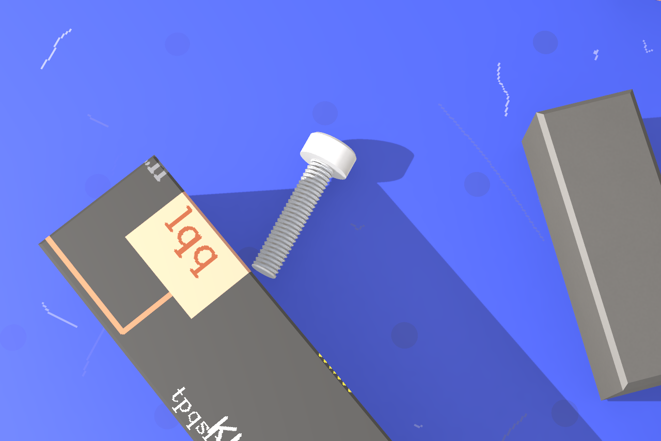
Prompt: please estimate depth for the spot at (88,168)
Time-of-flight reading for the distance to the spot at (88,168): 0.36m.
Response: 0.36m

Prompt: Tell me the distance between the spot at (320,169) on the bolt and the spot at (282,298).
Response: 0.039m

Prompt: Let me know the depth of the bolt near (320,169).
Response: 0.349m

